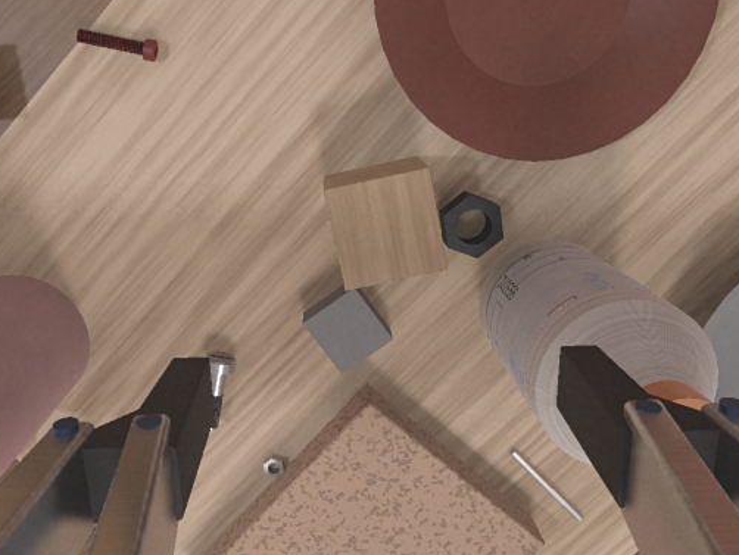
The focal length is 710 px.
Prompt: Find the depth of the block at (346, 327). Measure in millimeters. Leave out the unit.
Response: 329

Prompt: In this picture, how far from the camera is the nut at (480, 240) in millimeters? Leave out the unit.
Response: 328

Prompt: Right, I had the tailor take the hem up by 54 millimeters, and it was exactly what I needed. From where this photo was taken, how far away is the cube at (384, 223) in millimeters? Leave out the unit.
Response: 290

